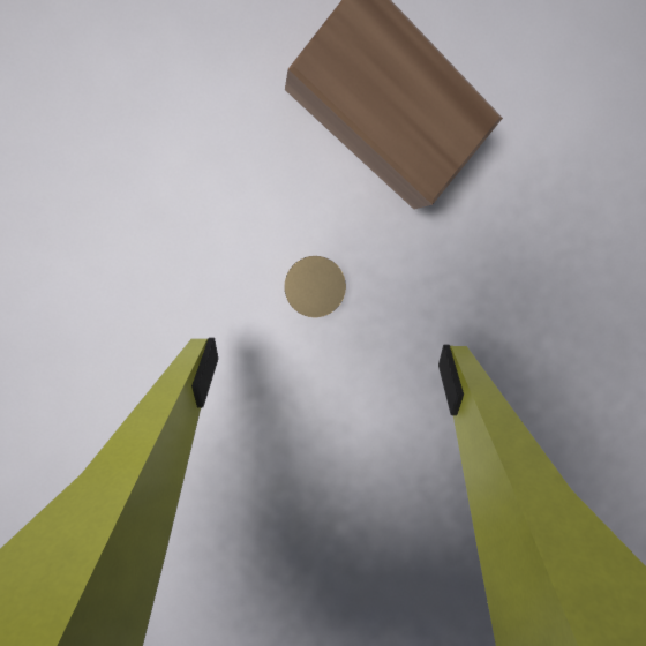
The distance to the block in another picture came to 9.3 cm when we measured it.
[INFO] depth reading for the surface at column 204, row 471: 15.3 cm
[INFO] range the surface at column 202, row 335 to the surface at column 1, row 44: 9.9 cm
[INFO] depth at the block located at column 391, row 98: 12.2 cm
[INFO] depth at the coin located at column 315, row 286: 14.5 cm
